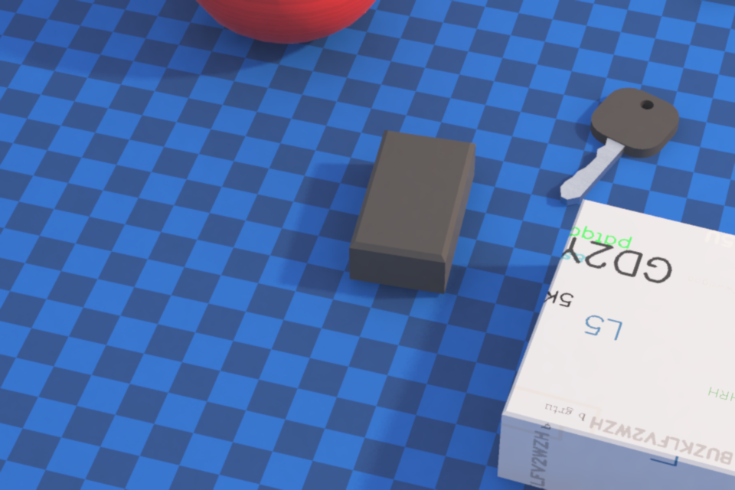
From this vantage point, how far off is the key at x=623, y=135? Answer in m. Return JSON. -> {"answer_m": 0.605}
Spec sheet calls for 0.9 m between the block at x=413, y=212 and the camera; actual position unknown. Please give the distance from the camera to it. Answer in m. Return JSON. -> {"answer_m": 0.568}
